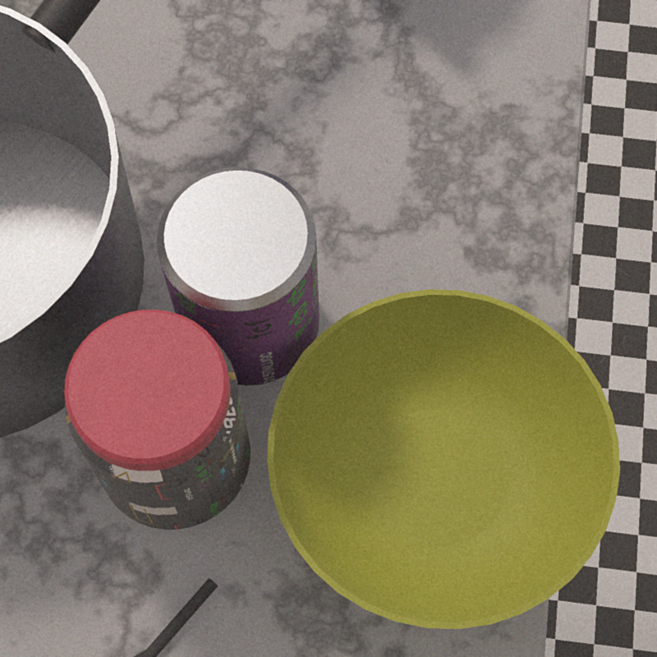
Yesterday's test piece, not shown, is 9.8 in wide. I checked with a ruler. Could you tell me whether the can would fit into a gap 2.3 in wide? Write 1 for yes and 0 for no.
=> 0
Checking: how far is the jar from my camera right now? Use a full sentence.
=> The distance from the camera to the jar is 23.2 in.
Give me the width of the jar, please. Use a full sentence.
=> Edge to edge, the jar spans 3 in.
